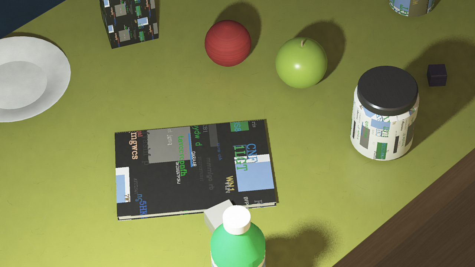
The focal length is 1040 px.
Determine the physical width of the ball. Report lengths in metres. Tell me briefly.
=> I'd estimate 0.065 meters.
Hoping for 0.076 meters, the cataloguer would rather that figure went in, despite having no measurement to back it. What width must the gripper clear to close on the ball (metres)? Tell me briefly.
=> Maybe 0.065 meters.
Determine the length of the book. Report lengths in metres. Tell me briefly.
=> Around 0.203 meters, longest side.
